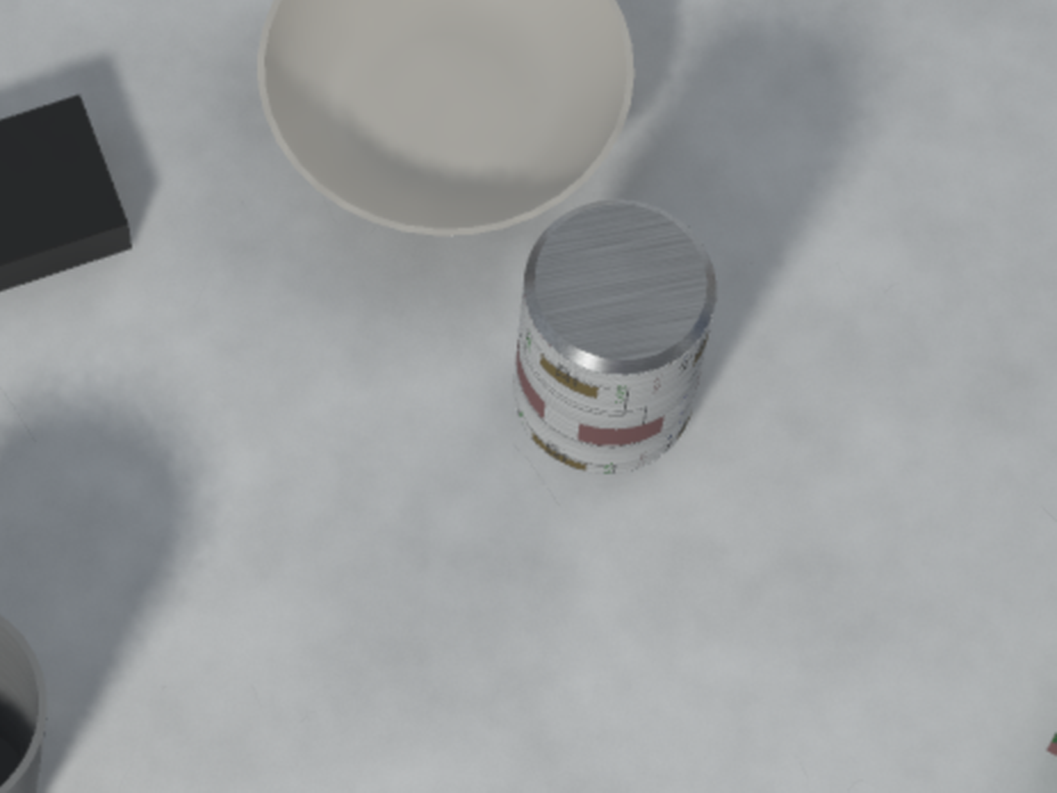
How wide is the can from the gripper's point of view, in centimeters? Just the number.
7
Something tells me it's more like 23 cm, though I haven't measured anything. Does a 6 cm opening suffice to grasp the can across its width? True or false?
False
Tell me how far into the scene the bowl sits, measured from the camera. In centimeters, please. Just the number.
151
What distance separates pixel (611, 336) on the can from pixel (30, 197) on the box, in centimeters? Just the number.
27
